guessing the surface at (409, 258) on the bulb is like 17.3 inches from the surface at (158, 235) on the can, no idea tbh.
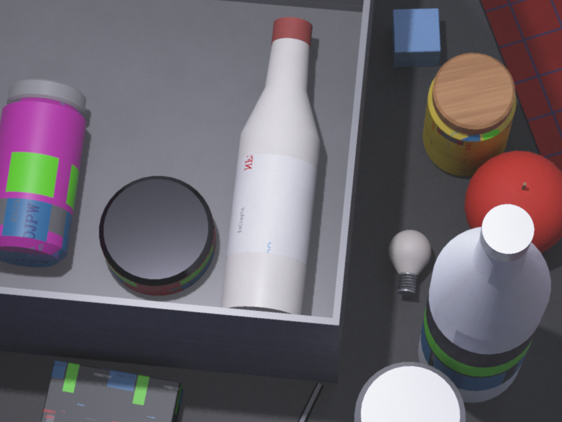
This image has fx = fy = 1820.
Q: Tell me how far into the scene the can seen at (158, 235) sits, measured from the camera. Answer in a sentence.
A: The z-distance from the camera to the can seen at (158, 235) is 52.6 inches.
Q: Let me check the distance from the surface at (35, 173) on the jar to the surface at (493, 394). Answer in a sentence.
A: Taking depth into account, the surface at (35, 173) on the jar and the surface at (493, 394) are 14.5 inches apart.
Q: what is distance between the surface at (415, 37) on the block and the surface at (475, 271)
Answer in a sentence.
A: A straight line from the surface at (415, 37) on the block to the surface at (475, 271) would be 12.7 inches long.
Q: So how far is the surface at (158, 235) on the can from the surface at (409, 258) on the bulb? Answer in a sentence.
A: Taking depth into account, the surface at (158, 235) on the can and the surface at (409, 258) on the bulb are 7.3 inches apart.
